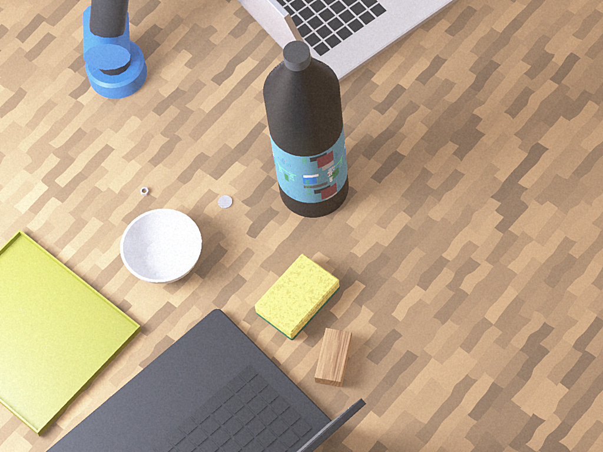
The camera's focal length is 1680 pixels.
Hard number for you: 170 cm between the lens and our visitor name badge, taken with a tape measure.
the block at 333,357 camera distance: 199 cm
